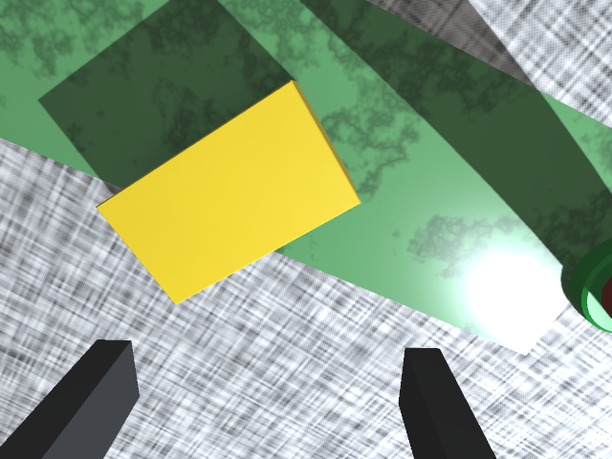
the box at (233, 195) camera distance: 23 cm
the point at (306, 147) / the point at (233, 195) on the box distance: 5 cm
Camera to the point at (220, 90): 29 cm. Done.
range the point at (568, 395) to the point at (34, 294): 54 cm
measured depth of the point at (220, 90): 29 cm
